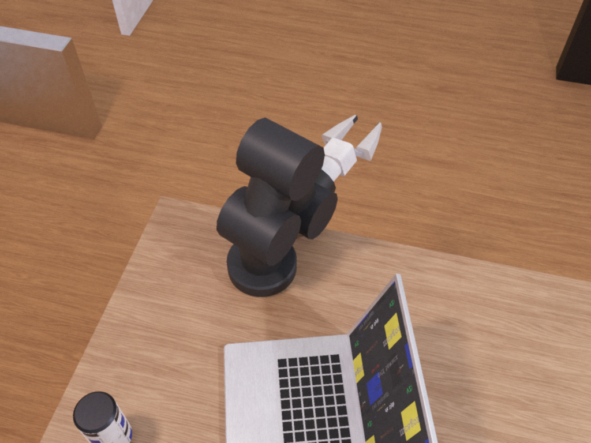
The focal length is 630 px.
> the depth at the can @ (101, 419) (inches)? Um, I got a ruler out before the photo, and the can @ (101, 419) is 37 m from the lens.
37 m can't be right. It looks like about 37.4 inches.
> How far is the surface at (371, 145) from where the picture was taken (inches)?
50.7 inches.
